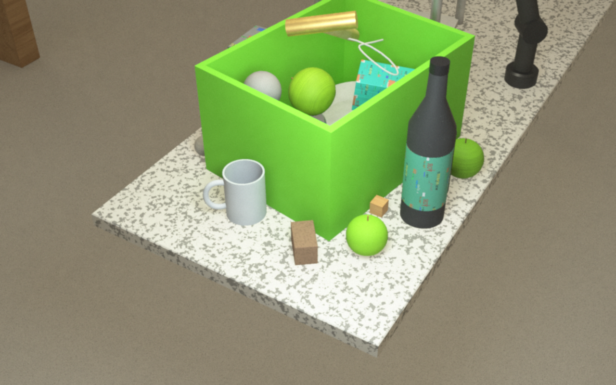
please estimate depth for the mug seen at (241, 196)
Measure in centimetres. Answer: About 125.7 cm from the camera.
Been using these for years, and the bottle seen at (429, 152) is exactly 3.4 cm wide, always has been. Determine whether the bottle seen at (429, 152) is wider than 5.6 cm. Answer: no
